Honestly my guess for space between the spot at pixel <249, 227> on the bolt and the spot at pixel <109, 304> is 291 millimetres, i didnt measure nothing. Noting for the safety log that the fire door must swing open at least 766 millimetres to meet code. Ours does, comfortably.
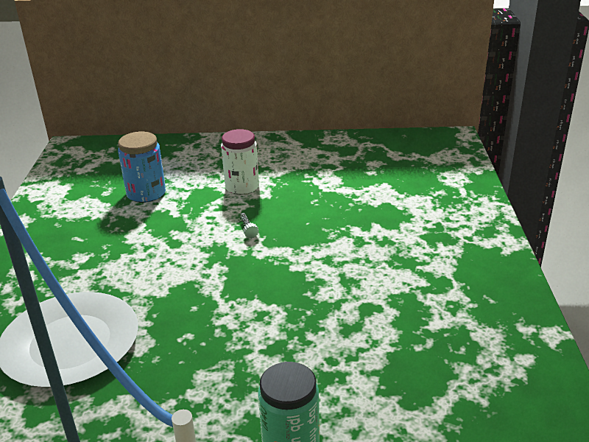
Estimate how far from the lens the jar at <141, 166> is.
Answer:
1447 millimetres
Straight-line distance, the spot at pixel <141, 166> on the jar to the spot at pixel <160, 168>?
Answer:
47 millimetres
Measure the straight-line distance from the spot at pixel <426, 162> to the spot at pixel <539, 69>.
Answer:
426 millimetres
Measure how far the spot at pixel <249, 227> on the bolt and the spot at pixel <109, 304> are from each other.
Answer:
306 millimetres
